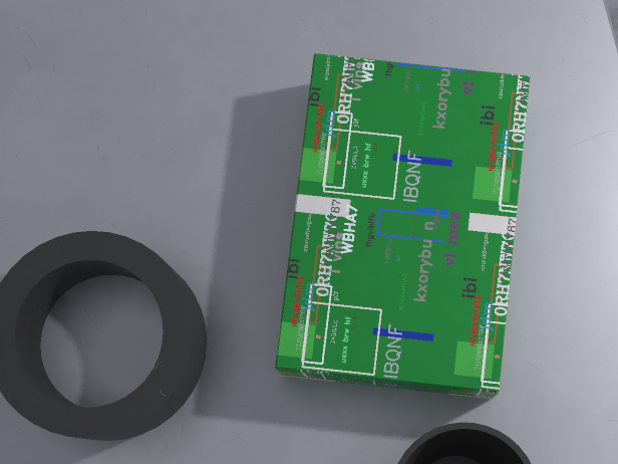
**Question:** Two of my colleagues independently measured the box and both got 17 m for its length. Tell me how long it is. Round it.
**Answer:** That 17 m doesn't fit this picture. I'd estimate 17 cm.

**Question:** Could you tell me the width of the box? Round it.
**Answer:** 11 cm

